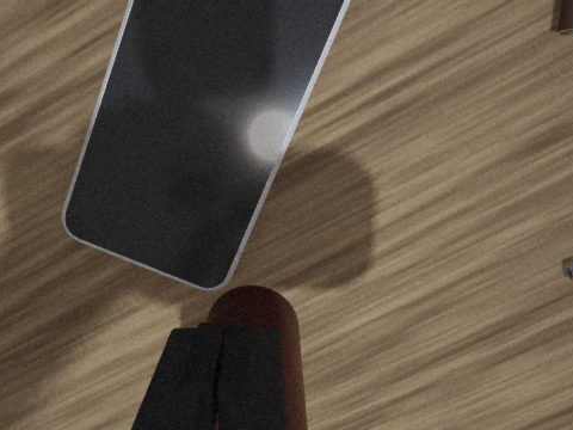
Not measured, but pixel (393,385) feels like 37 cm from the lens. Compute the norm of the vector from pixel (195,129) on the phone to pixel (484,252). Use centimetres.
12.2 centimeters
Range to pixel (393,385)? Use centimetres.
20.7 centimeters
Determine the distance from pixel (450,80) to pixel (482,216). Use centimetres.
5.4 centimeters
